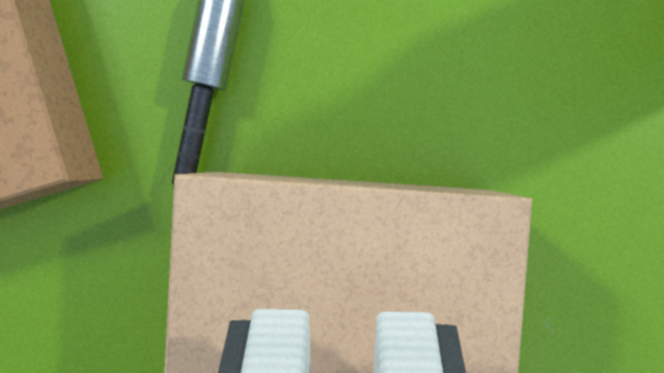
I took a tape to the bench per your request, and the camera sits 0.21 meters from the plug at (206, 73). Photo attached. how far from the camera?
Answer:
0.21 meters
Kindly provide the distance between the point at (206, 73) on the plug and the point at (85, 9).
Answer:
0.065 meters
